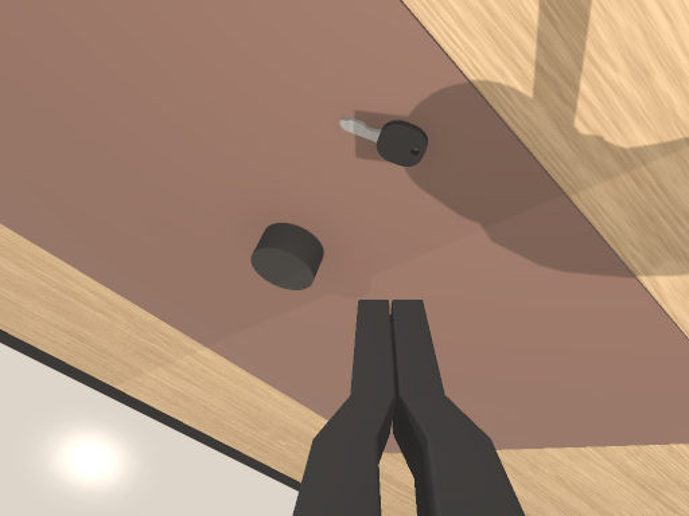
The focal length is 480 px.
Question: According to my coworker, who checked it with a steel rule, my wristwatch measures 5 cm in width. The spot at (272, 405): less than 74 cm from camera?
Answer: Yep.

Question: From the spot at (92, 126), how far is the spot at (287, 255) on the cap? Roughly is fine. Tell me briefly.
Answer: 13 cm

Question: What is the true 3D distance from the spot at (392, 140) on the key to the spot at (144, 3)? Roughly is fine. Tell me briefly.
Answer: Straight line: 12 cm.

